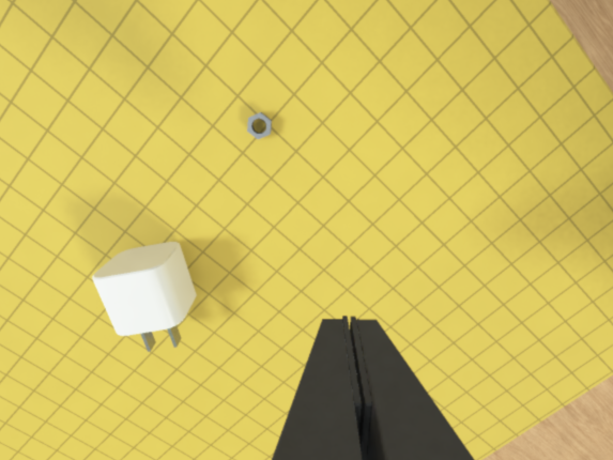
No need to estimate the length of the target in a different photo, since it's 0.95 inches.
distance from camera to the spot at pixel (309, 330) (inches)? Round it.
Somewhere near 7 inches.
